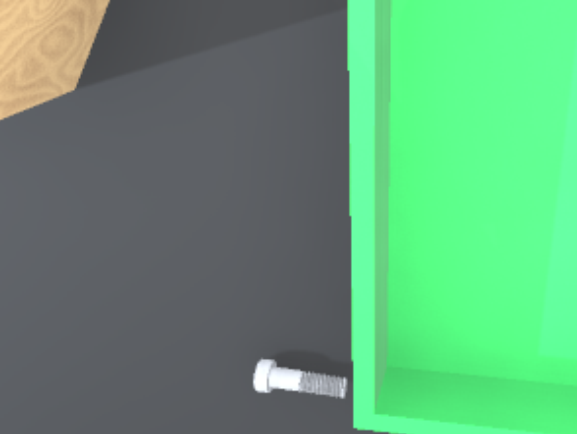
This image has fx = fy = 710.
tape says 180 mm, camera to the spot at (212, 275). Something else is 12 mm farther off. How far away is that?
192 mm
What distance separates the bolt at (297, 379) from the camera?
178 mm
